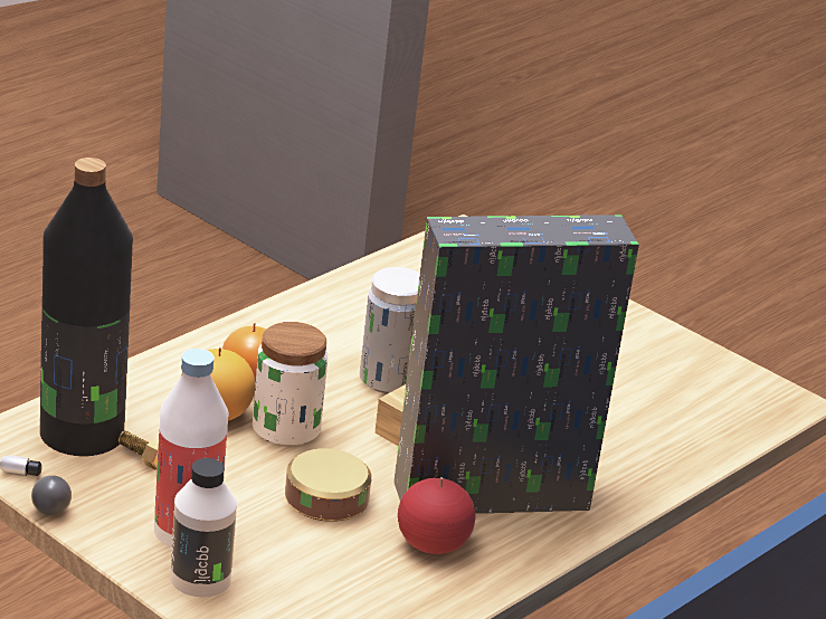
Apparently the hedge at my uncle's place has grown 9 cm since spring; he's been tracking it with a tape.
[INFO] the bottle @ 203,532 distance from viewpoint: 205 cm
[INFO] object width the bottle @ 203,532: 6 cm
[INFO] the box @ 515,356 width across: 20 cm
